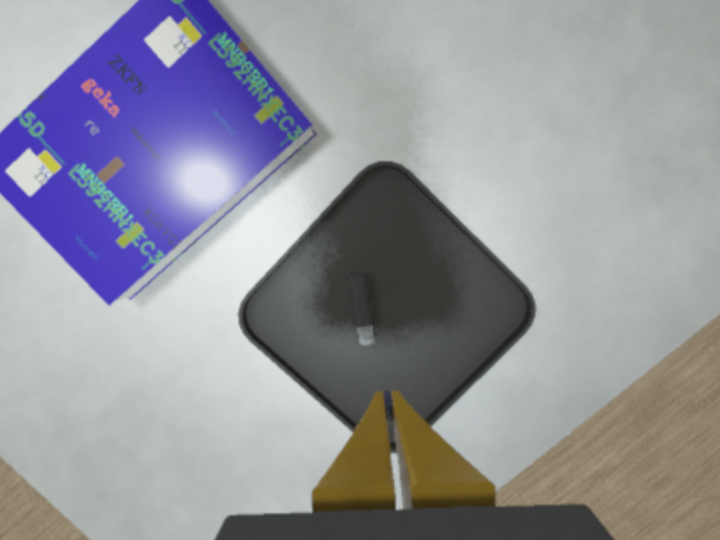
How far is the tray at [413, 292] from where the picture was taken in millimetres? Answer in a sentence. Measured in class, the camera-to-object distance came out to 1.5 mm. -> About 280 mm, going by the photo. Is 1.5 mm a typo?
